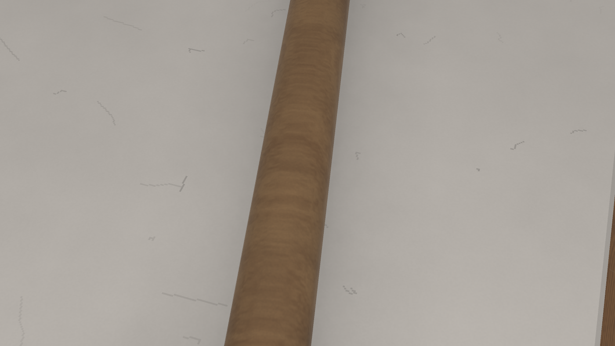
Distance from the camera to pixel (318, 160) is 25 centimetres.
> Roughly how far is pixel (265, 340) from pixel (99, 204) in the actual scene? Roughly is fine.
roughly 9 centimetres
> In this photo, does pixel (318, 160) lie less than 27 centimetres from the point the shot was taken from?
yes
